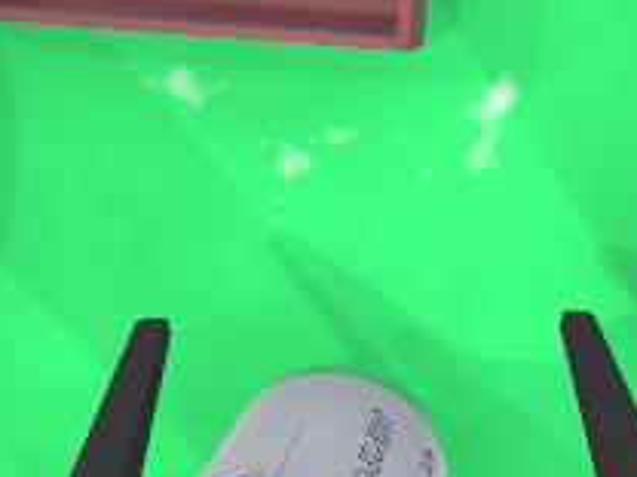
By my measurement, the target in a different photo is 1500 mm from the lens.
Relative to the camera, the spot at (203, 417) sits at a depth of 246 mm.
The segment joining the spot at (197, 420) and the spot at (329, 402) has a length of 56 mm.
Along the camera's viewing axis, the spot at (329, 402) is 209 mm out.
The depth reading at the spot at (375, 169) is 213 mm.
